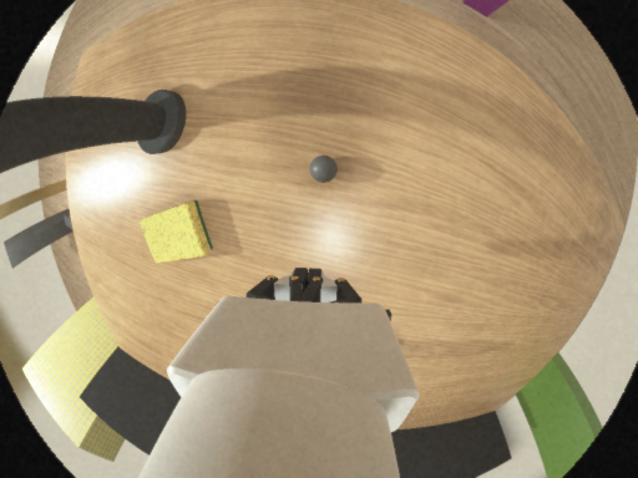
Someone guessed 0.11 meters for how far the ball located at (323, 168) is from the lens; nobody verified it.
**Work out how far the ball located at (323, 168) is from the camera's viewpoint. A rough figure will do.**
Around 0.19 meters.

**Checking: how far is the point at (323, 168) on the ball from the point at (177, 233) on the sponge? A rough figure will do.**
Around 0.21 meters.

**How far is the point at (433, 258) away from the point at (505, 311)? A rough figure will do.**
Around 0.24 meters.

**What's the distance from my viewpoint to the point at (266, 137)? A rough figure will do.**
Around 0.21 meters.

